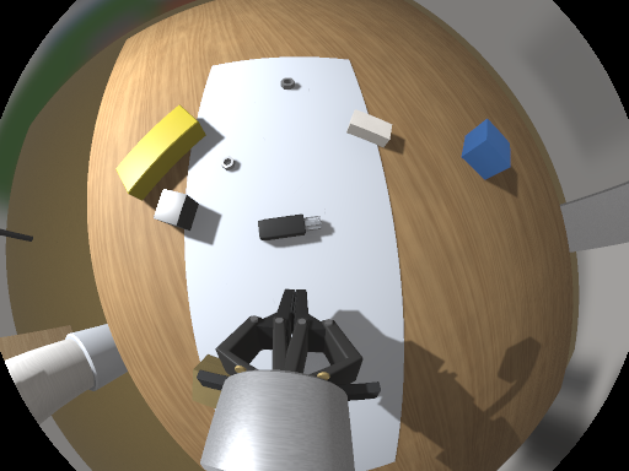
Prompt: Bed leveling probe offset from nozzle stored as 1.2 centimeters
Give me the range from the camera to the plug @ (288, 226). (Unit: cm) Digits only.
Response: 18

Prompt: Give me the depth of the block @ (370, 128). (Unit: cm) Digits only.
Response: 20.3

